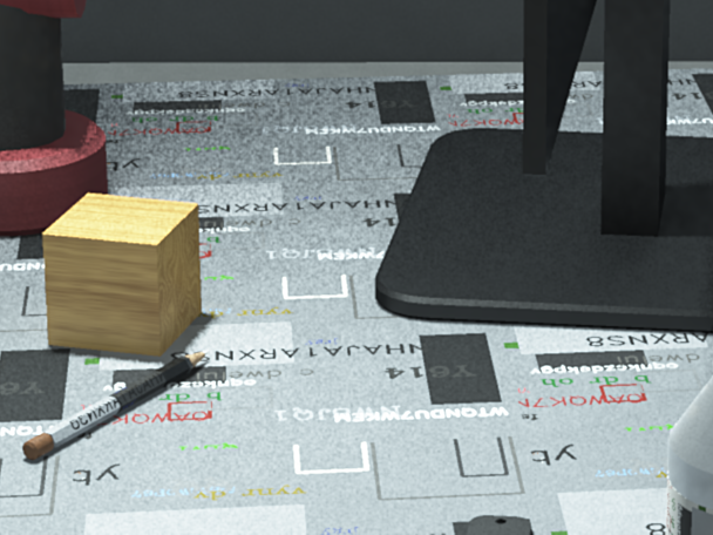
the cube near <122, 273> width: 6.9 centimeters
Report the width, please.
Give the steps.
Actual size ≈ 6.9 cm (from the question)
Answer: 6.9 cm
